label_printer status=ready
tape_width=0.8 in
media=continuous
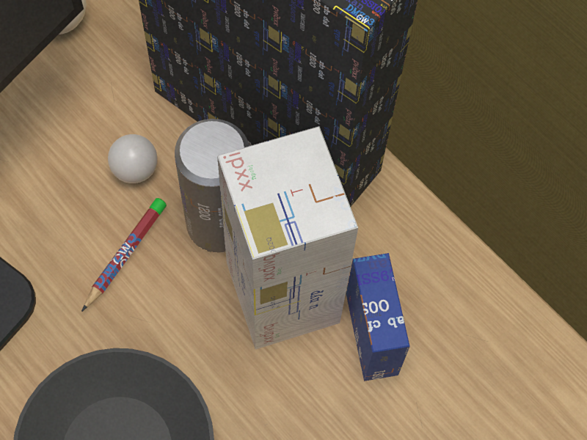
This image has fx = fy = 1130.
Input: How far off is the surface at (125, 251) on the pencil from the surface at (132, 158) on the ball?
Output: approximately 2.9 in
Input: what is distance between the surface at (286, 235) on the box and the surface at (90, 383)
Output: approximately 9.3 in
